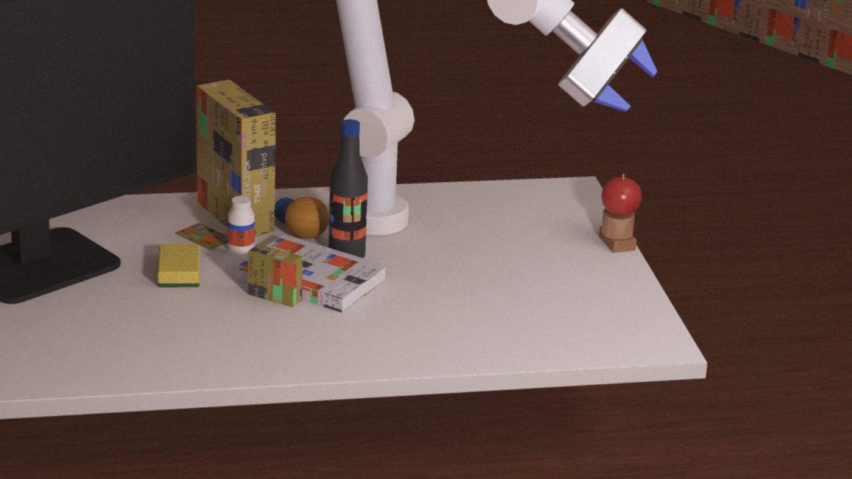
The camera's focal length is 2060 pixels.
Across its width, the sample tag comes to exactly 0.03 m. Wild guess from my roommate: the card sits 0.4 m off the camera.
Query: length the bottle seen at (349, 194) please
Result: ~0.22 m.
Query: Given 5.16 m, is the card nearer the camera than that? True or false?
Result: True.
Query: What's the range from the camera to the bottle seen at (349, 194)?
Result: ~3.25 m.
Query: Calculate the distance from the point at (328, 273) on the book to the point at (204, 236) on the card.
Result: ~0.27 m.
